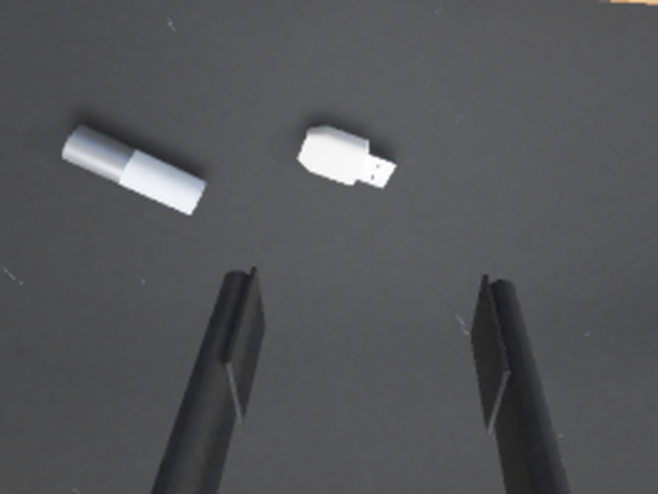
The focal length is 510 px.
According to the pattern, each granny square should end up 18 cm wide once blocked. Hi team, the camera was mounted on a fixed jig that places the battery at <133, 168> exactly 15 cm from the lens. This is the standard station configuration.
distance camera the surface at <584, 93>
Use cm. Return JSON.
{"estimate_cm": 13}
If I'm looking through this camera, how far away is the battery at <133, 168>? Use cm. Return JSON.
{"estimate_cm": 15}
